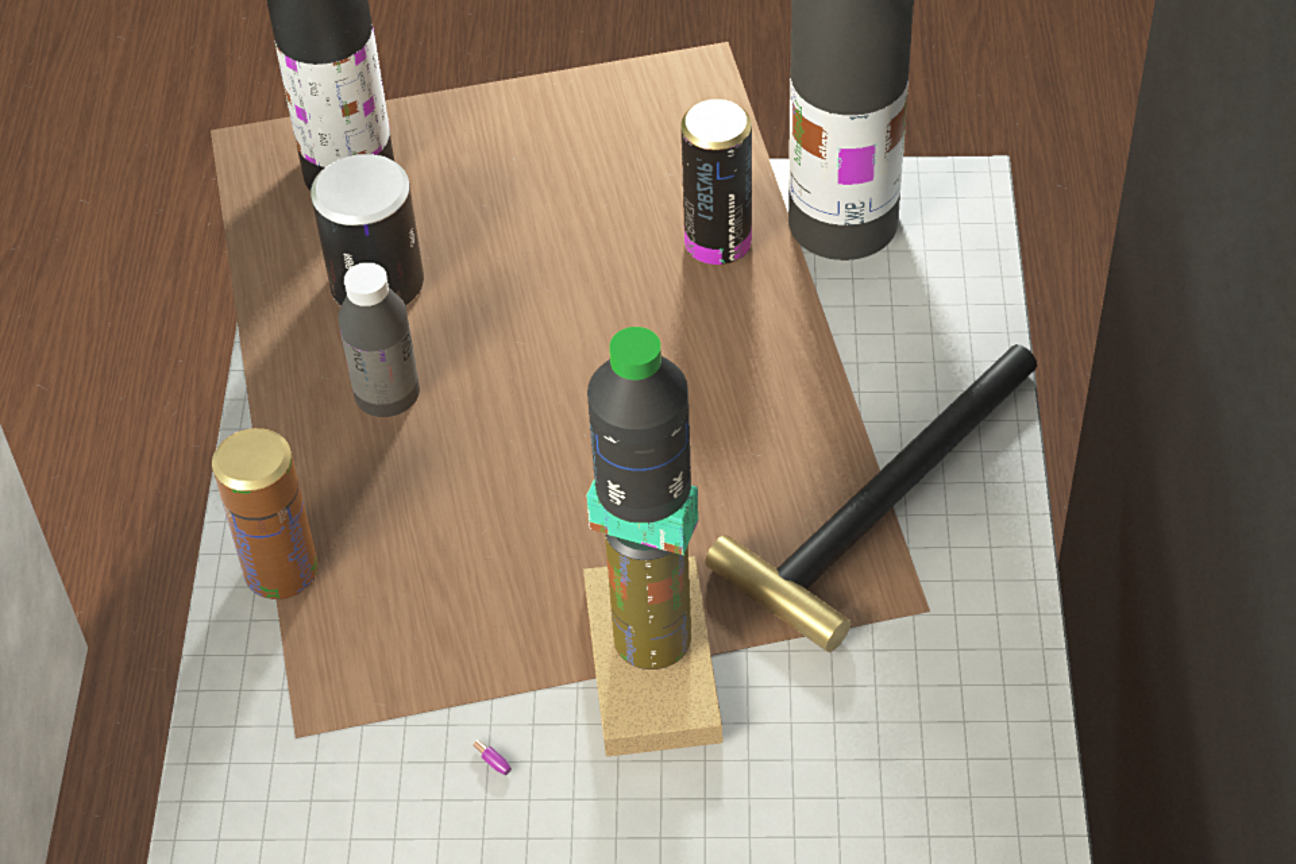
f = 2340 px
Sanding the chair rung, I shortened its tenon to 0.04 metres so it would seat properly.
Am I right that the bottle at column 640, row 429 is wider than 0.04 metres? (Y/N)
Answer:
Y.
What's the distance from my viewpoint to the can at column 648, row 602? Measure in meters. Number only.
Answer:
1.51
